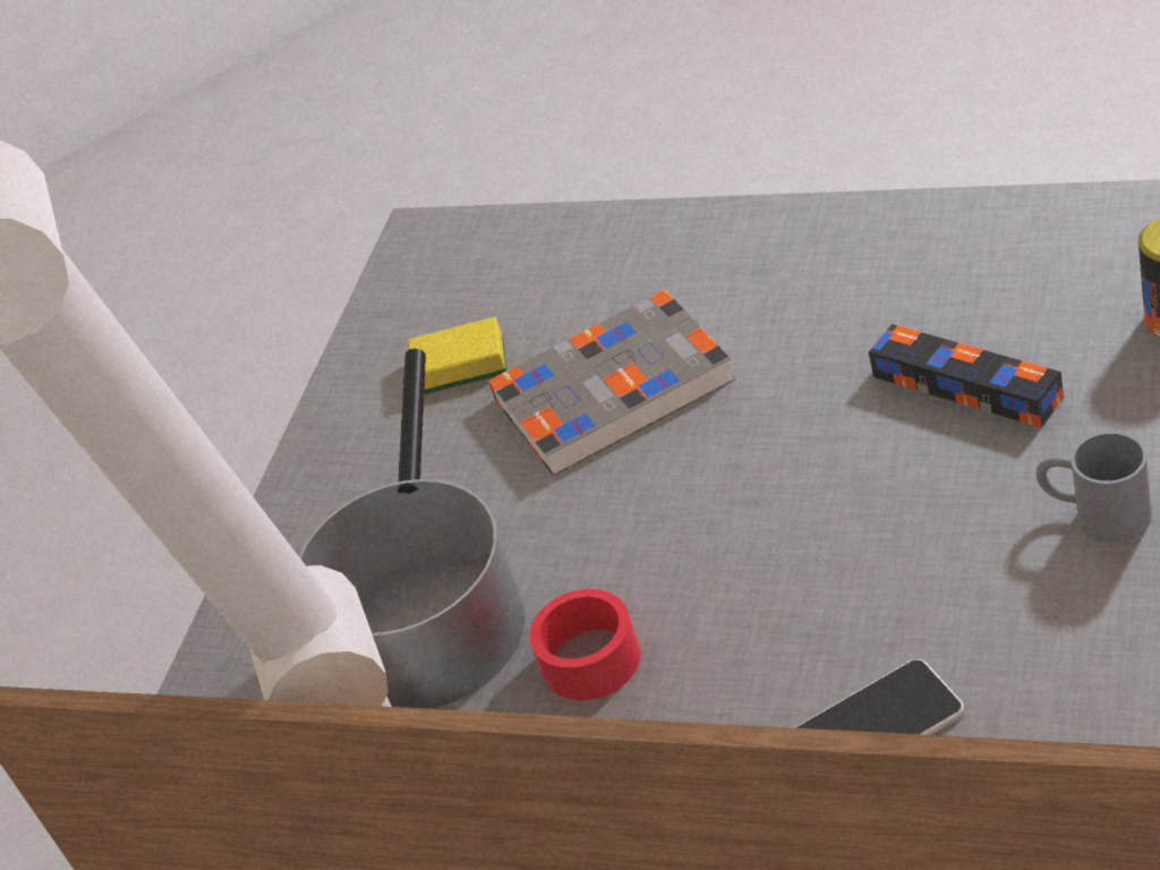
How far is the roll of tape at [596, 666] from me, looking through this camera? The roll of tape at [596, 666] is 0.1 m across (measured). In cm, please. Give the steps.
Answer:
Physical size = 10.0 cm (your figure)
Endpoints: (537, 660), (634, 628)
Size in the image = sqrt((634 - 537)^2 + (660 - 628)^2) = 102 px
Focal length: about 2090 px
Depth = focal length * physical size / size in the image = 2090 * 10.0 / 102 = 204.9 cm
